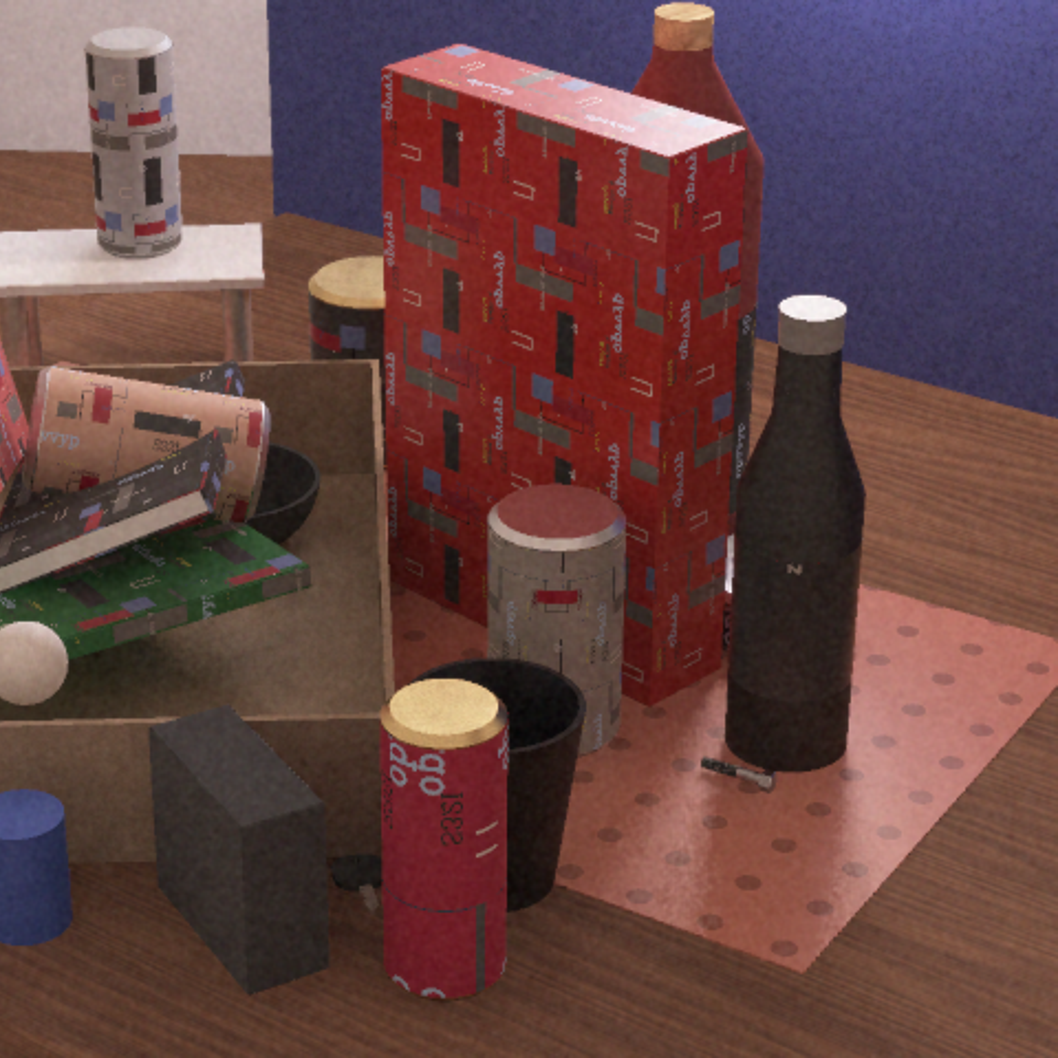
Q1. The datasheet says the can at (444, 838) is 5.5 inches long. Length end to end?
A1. 5.5 inches

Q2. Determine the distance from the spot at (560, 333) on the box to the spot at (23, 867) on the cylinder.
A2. About 14.8 inches

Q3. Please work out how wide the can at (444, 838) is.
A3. About 2 inches

